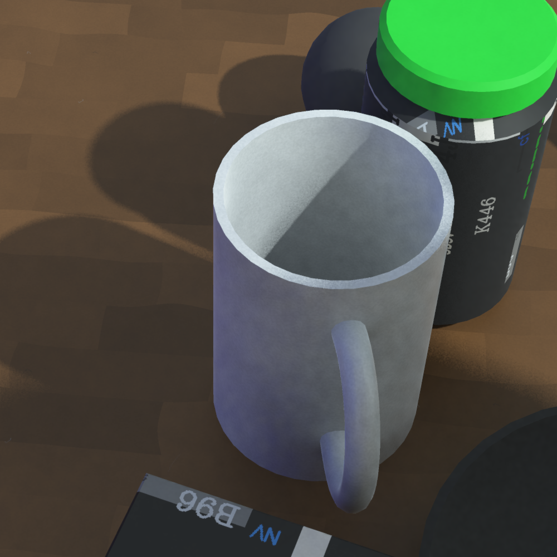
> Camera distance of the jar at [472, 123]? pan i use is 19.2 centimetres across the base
It's roughly 44.3 centimetres from the lens.
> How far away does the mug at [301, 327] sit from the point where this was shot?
Its depth is about 41.8 centimetres.
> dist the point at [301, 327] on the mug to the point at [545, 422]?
It's about 9.8 centimetres.
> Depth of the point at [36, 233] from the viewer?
It's about 54.3 centimetres away.
